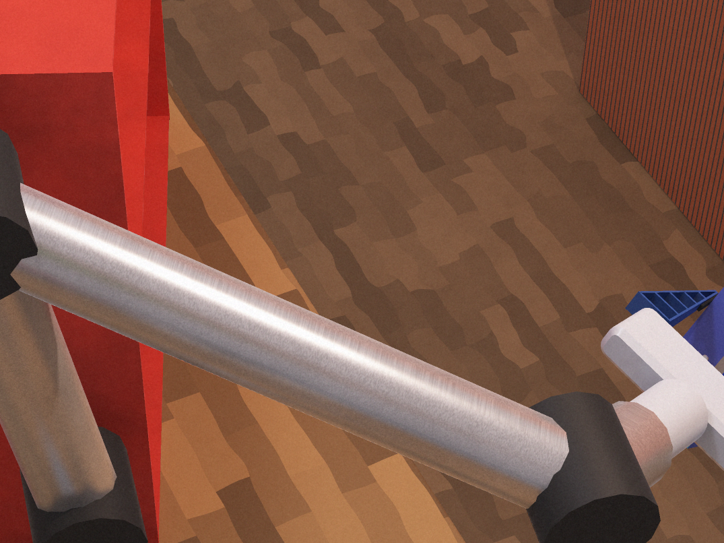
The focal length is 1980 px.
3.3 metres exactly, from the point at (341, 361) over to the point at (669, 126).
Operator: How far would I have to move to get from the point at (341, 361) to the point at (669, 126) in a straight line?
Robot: 3.3 metres.
